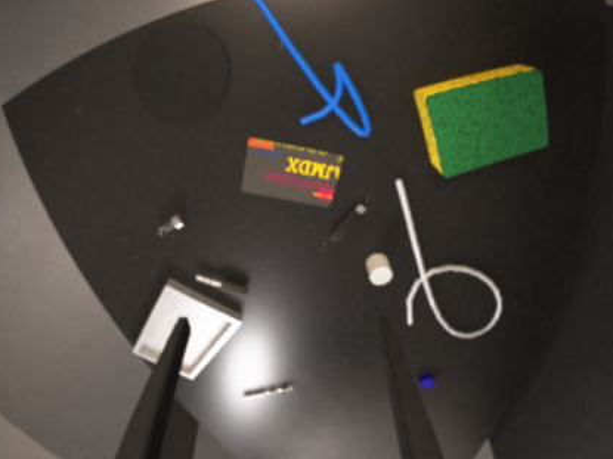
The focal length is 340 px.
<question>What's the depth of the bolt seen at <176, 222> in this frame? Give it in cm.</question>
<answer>31.3 cm</answer>
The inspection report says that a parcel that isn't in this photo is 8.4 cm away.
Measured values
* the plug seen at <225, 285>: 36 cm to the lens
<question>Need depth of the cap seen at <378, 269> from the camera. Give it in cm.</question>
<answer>33.4 cm</answer>
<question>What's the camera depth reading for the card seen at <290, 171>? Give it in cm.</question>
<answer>30.2 cm</answer>
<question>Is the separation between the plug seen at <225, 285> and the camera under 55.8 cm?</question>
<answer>yes</answer>
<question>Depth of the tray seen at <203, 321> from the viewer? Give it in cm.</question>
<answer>40.2 cm</answer>
